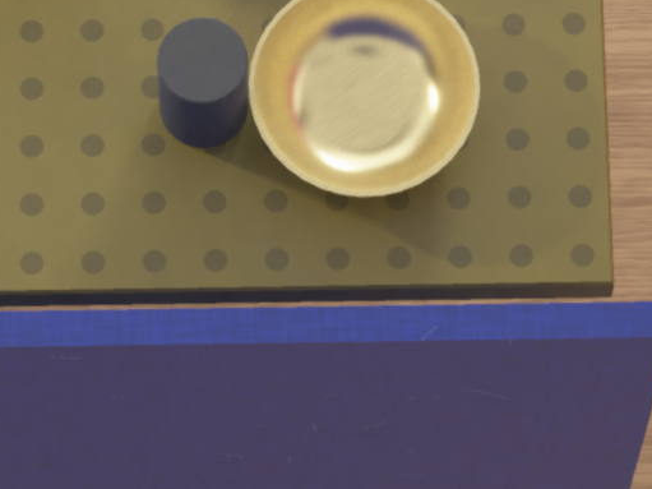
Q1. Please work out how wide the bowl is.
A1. I'd say 13 centimetres.

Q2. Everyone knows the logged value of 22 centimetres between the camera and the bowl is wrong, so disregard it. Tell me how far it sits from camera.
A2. Somewhere near 313 centimetres.

